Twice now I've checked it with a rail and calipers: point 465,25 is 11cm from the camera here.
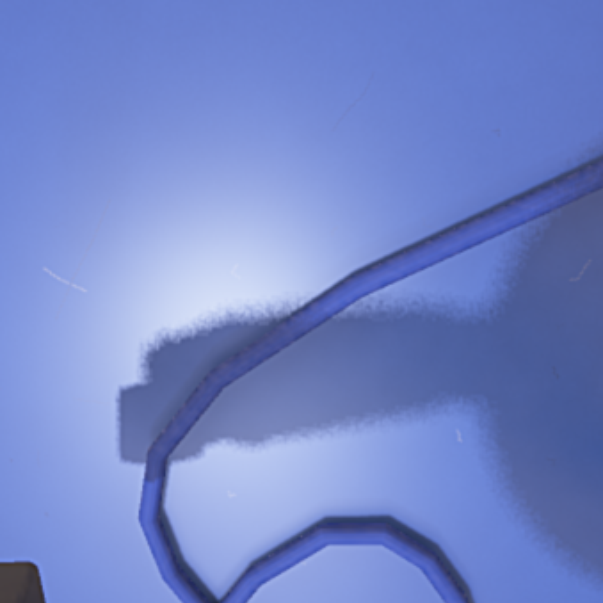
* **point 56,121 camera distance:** 12.1cm
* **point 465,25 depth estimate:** 11cm
